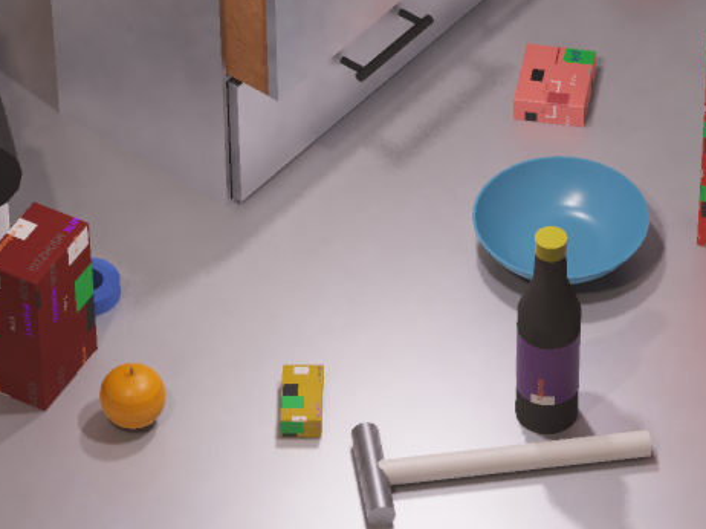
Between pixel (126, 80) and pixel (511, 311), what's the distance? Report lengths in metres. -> The distance is about 0.46 meters.
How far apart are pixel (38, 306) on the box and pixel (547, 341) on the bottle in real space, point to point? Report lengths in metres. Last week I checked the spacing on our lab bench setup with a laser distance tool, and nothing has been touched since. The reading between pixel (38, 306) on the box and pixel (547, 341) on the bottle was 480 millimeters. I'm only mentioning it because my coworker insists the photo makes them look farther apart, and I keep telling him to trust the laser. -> It's 0.48 meters, as stated.
